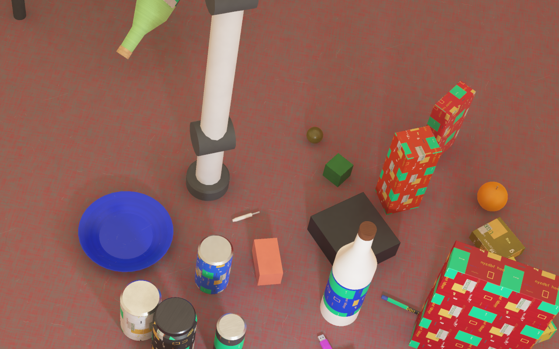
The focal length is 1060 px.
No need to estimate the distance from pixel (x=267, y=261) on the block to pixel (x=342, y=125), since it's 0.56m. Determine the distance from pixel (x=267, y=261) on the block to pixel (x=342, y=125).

0.56m

